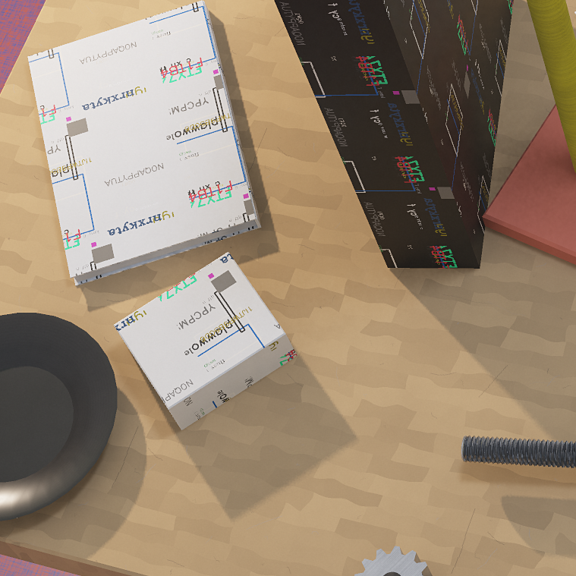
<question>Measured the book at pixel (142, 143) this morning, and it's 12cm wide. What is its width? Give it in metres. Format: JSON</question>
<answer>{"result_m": 0.12}</answer>
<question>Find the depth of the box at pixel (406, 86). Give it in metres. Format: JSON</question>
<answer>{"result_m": 1.33}</answer>
